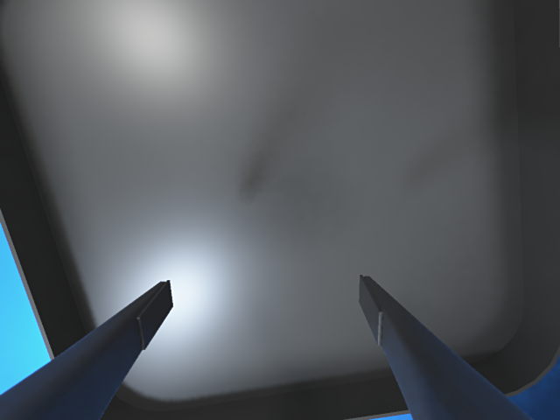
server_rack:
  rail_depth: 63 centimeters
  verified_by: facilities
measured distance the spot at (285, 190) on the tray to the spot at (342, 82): 6.7 centimeters.
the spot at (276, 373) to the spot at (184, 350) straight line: 6.3 centimeters.
